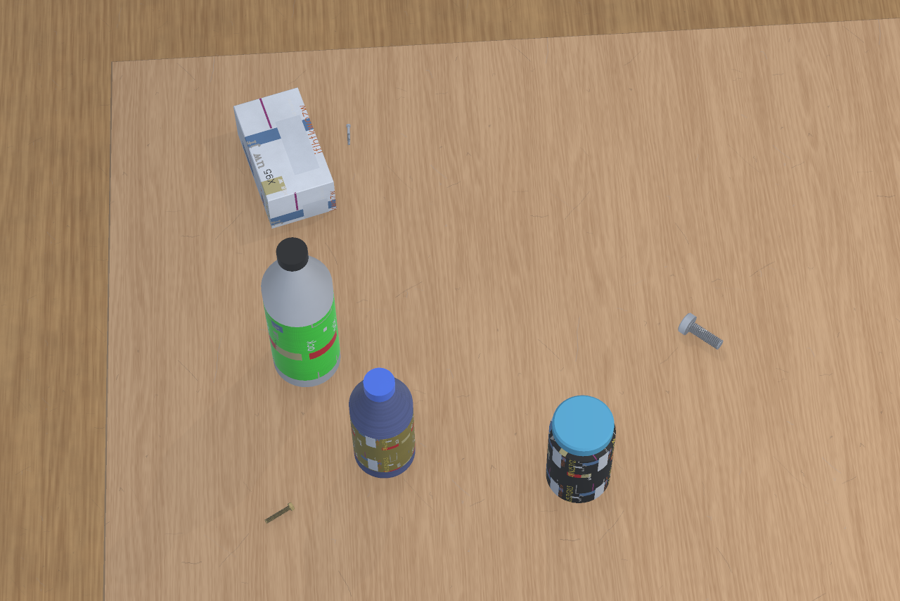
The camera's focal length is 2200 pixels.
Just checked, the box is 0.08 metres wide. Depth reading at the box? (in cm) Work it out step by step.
Real size ~ 8.0 cm (as stated)
Edges: (251, 169), (319, 145)
Apparent size = sqrt((319 - 251)**2 + (169 - 145)**2) = 72 px
Depth = focal length * real size / apparent size = 2200 * 8.0 / 72 = 244.4 cm
